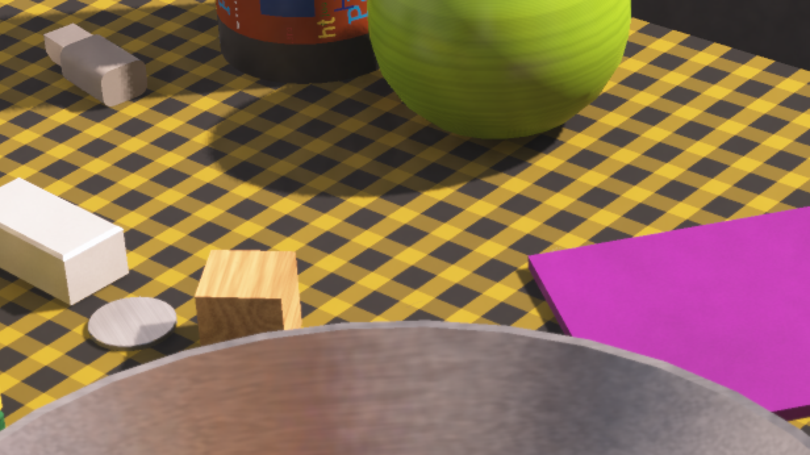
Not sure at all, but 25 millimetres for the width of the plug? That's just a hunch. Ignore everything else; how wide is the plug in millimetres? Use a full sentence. The plug has a width of 19 millimetres.
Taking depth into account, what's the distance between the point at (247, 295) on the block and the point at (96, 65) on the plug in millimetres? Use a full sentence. The segment joining the point at (247, 295) on the block and the point at (96, 65) on the plug has a length of 176 millimetres.
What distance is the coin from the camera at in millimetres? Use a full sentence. Along the camera's viewing axis, the coin is 696 millimetres out.
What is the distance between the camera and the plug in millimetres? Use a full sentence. Seen from the camera, the plug lies at a depth of 807 millimetres.
